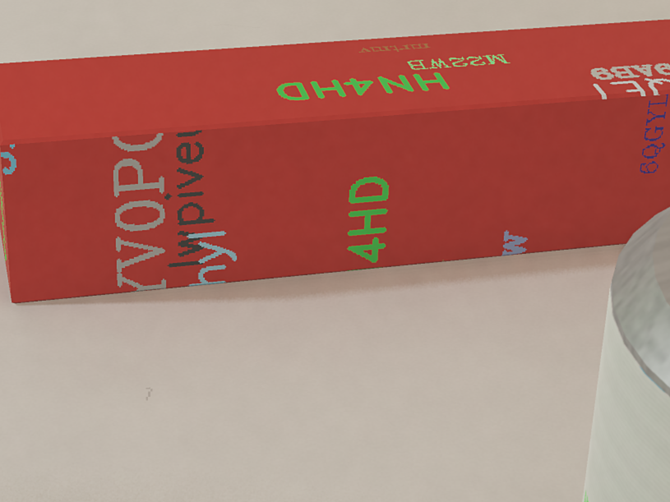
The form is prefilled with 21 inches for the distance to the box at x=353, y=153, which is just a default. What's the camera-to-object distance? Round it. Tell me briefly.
Depth: 16 inches.
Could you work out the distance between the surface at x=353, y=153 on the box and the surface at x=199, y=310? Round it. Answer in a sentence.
I'd say 2 inches.
